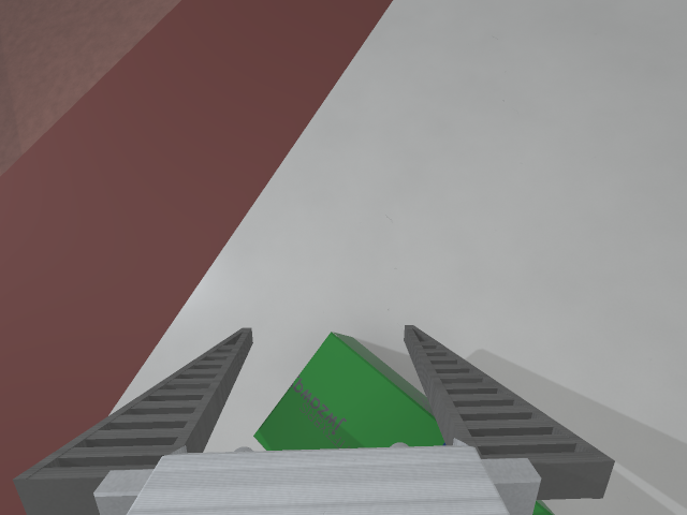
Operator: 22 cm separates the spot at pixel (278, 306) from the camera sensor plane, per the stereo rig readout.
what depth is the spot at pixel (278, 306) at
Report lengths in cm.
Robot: 22
